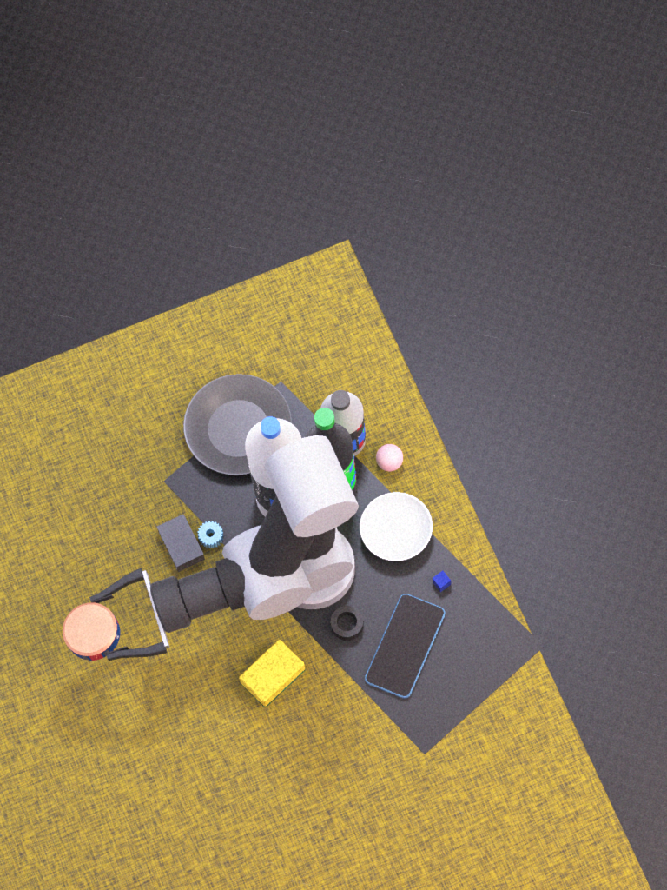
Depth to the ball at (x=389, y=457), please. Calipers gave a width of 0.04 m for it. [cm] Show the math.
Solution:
Physical span = 4.0 cm (from the question)
Opposite edges: (376, 457), (402, 457)
Span in pixels = 402 - 376 = 26 px
Focal length: about 2660 px
Distance from the camera = focal length * physical span / span in pixels = 2660 * 4.0 / 26 = 409.2 cm
